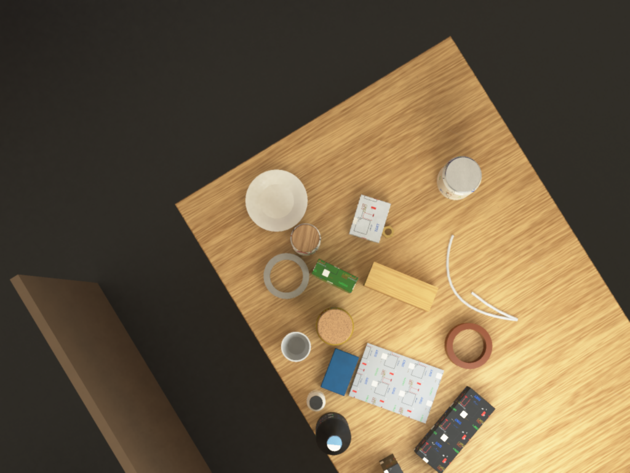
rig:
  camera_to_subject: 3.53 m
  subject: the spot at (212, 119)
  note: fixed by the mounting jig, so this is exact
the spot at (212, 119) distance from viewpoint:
3.53 m.
